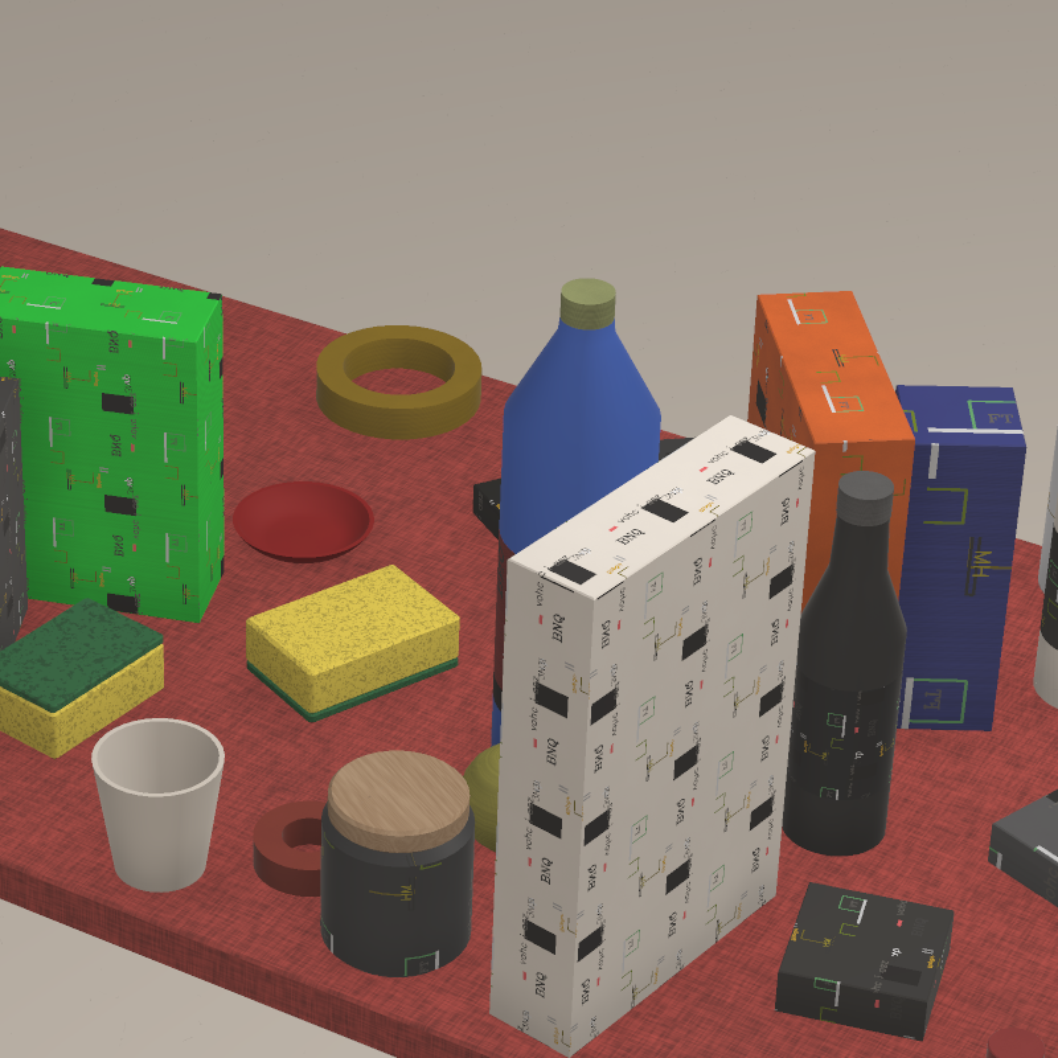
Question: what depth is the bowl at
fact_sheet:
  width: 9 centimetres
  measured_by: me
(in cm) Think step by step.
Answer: True size ≈ 9.0 cm (your figure)
Opposite edges: (233, 522), (373, 522)
Apparent size = 373 - 233 = 140 px
Focal length ≈ 3910 px
Distance from the camera = focal length × true size / apparent size = 3910 × 9.0 / 140 = 251.4 cm
